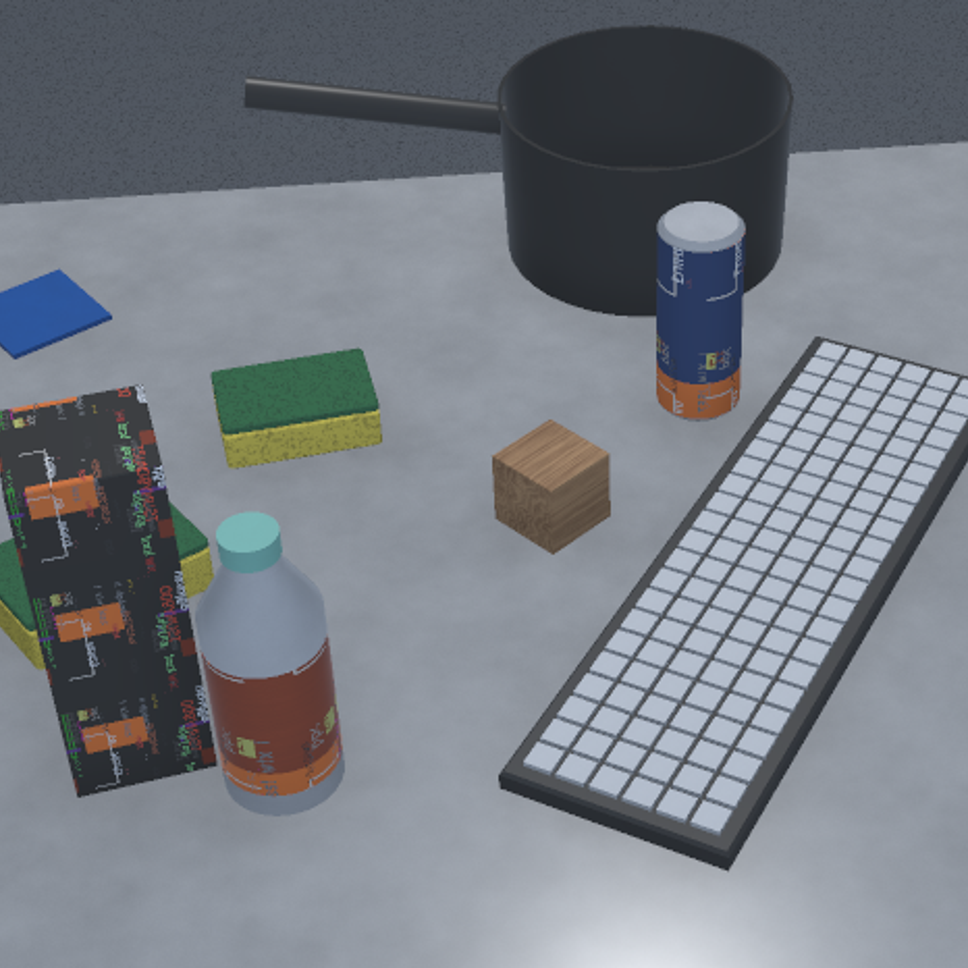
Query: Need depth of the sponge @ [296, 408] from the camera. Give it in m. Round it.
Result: 1.32
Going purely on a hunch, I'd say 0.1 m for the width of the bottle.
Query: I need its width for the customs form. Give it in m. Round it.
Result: 0.06
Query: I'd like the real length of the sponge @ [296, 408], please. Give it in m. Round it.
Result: 0.1
